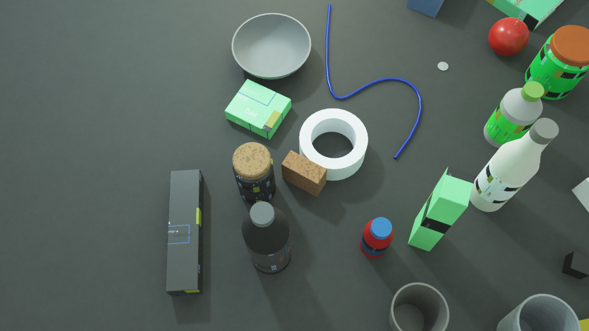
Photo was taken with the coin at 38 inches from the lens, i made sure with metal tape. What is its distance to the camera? 38 inches
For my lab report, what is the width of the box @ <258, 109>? 3.8 inches
